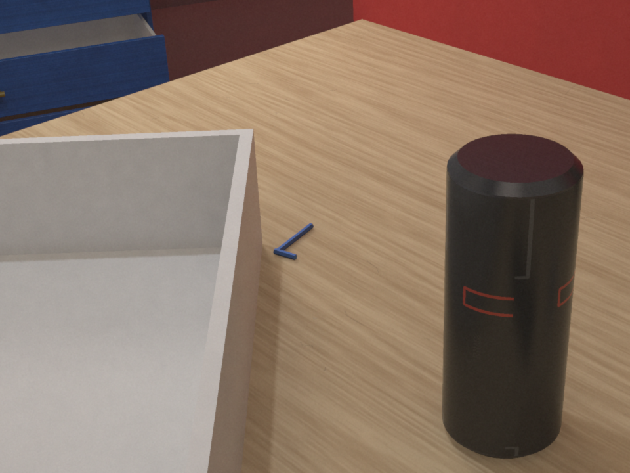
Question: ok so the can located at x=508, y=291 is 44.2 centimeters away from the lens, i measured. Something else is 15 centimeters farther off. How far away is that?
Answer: 59.2 centimeters

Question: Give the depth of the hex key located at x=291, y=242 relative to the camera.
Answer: roughly 67.4 centimeters

